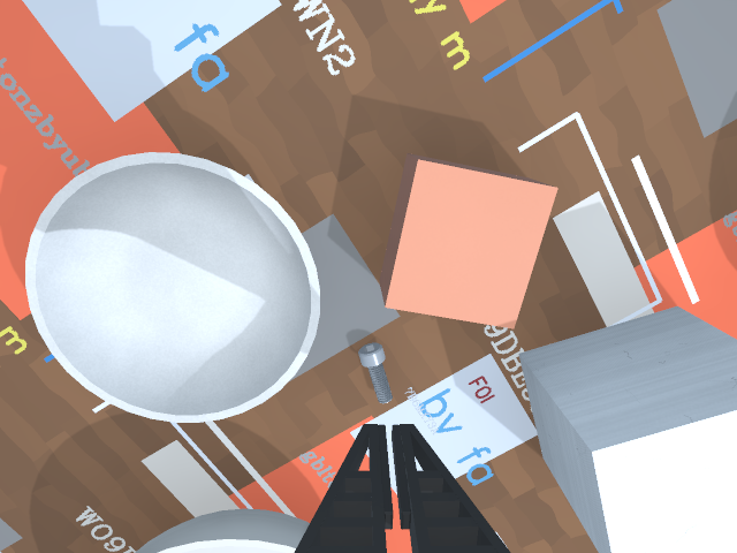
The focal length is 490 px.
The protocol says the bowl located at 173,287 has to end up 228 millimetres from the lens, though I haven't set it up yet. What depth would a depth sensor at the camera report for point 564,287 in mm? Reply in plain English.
About 184 millimetres from the camera.
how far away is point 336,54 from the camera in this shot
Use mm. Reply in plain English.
155 millimetres or so.
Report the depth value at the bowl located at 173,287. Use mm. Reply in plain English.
About 171 millimetres.
